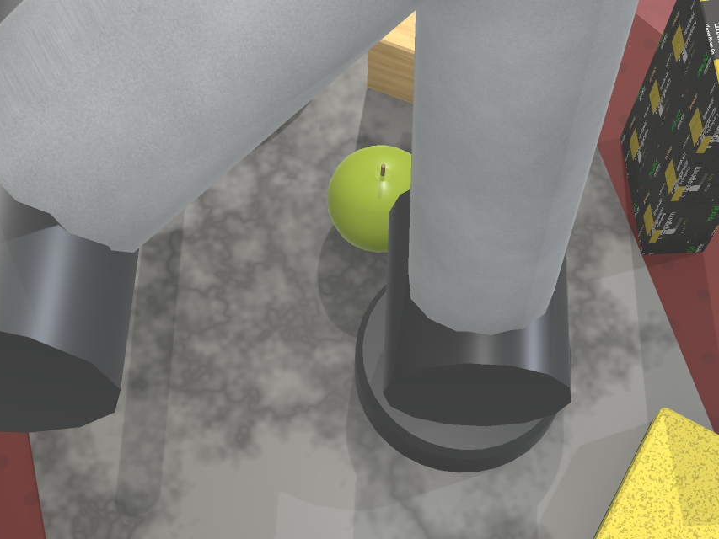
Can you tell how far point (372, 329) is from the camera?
approx. 69.4cm
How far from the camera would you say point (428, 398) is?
approx. 61.3cm
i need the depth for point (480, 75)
approx. 38.7cm
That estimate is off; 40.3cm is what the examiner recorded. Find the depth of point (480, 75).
40.3cm
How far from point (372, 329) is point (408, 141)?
approx. 15.7cm
